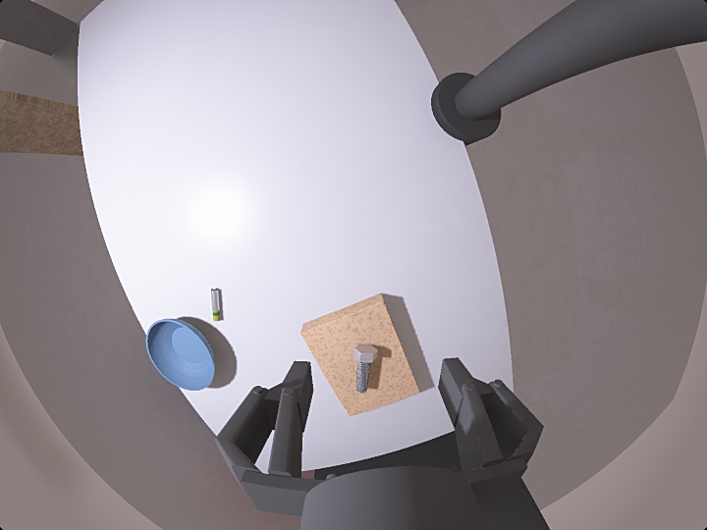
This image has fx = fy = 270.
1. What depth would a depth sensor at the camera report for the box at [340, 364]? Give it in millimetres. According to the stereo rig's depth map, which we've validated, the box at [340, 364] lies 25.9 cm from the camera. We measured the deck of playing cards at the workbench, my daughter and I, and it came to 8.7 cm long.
259 mm
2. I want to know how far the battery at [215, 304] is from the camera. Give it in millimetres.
256 mm
